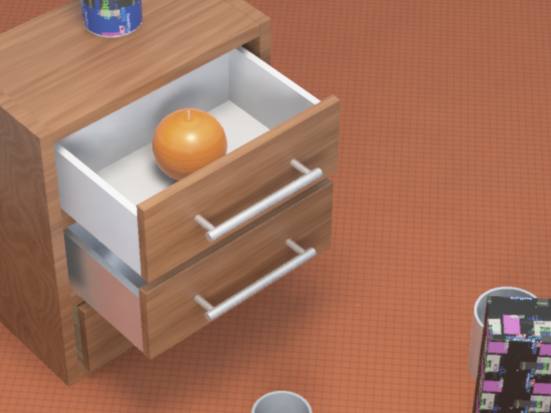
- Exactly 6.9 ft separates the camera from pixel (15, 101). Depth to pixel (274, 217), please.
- Depth: 7.2 ft.
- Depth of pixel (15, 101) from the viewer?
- It's 6.9 ft, as stated.
